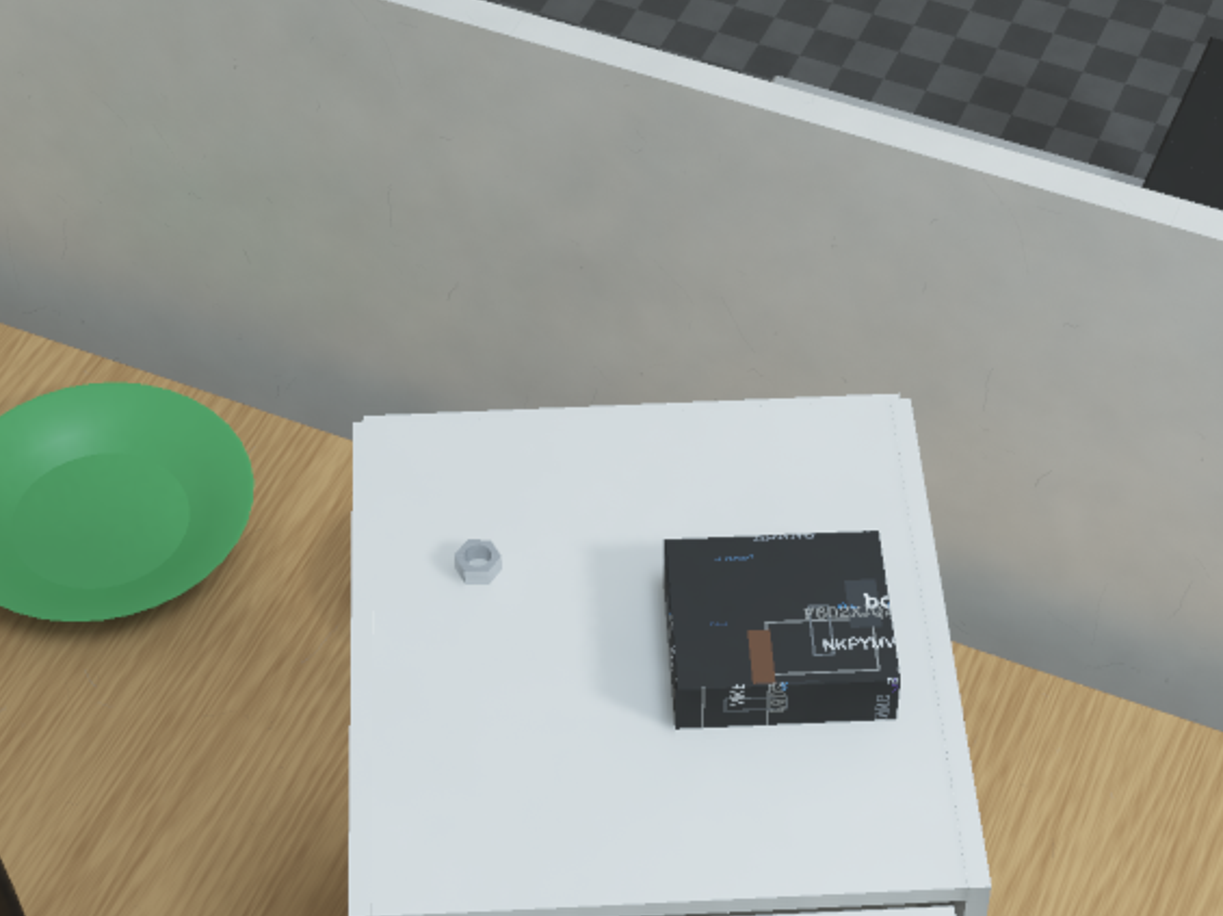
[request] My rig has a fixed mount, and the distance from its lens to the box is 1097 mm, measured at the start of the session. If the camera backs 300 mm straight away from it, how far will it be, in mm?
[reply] 1397
